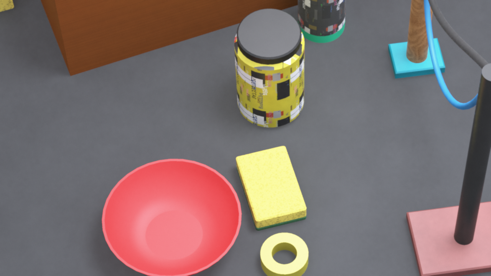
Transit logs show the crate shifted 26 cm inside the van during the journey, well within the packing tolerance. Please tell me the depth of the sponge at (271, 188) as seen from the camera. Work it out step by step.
Actual span ~ 6.9 cm
Edges: (245, 196), (296, 180)
Span in the image = sqrt((296 - 245)**2 + (196 - 180)**2) = 53 px
Focal length ~ 1480 px
Distance = focal length * actual span / span in the image = 1480 * 6.9 / 53 = 192.7 cm
